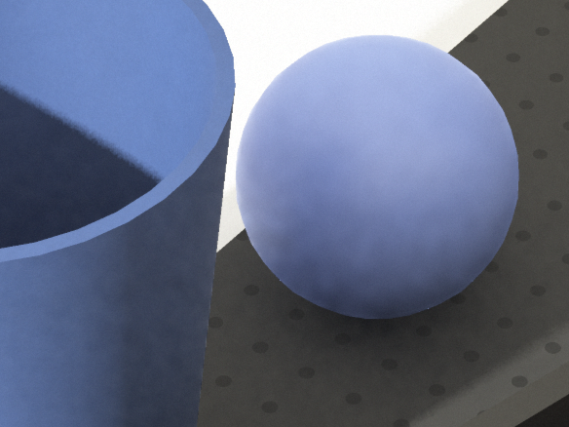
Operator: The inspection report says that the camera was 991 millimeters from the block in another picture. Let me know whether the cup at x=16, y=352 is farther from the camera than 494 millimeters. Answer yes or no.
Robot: No
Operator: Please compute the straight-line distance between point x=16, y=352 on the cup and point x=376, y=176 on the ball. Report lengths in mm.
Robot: 106 millimeters
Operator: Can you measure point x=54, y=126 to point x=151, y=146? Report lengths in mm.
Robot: 21 millimeters
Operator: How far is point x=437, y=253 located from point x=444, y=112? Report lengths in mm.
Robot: 27 millimeters
